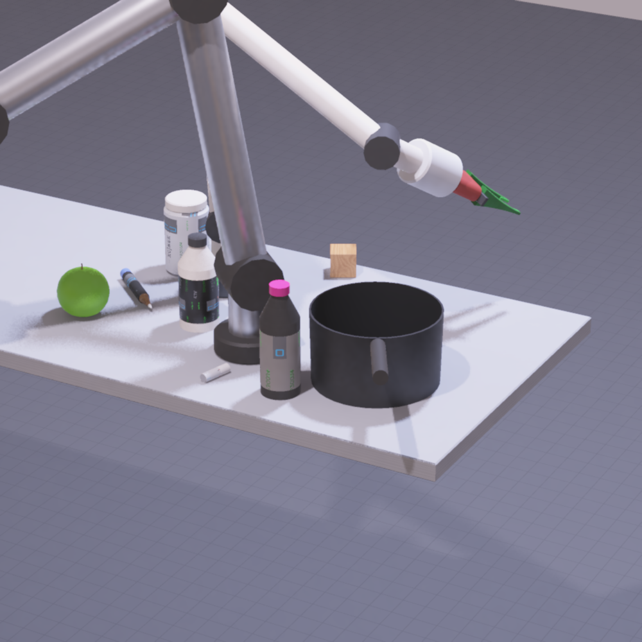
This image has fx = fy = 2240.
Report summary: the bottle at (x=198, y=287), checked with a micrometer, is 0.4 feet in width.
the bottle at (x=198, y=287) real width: 0.4 feet
